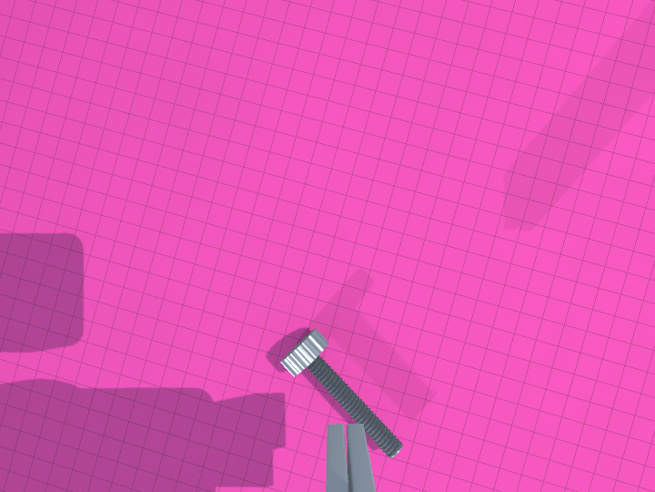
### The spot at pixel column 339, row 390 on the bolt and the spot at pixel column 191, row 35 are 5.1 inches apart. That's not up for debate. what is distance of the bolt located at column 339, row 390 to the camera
6.2 inches

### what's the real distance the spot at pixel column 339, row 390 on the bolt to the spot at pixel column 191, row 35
5.1 inches

